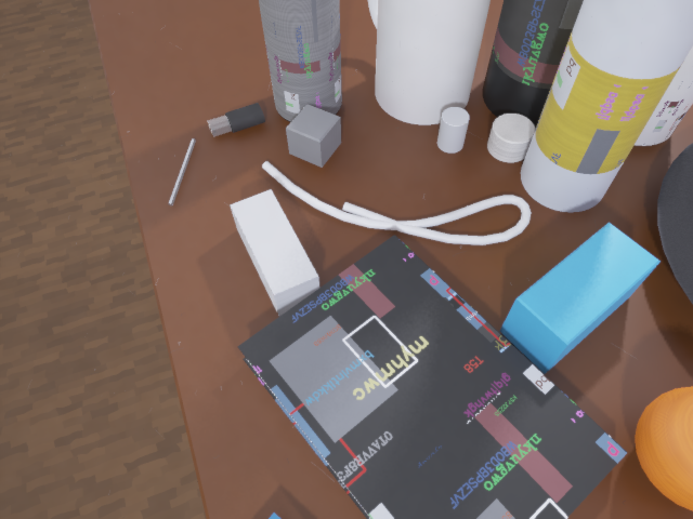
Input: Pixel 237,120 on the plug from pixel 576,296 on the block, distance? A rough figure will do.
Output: About 0.27 metres
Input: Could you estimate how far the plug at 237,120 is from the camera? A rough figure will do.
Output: About 0.43 metres
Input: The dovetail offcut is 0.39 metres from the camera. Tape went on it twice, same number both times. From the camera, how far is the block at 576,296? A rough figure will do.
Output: About 0.31 metres
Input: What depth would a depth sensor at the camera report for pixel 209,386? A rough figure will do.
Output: About 0.33 metres
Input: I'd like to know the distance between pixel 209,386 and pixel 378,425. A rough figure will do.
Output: About 0.1 metres
